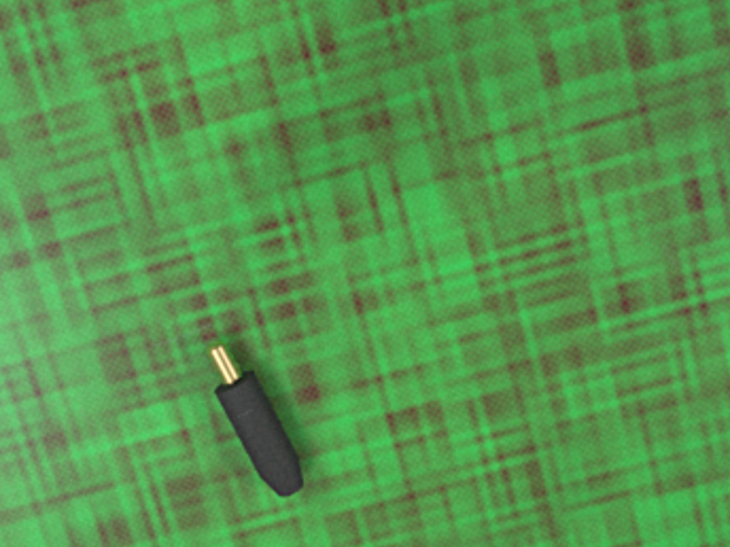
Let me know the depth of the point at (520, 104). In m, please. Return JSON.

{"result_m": 0.248}

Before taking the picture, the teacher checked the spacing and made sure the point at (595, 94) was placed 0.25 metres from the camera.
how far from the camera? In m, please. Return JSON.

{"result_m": 0.25}

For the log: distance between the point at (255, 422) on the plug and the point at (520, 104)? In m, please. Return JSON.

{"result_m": 0.103}

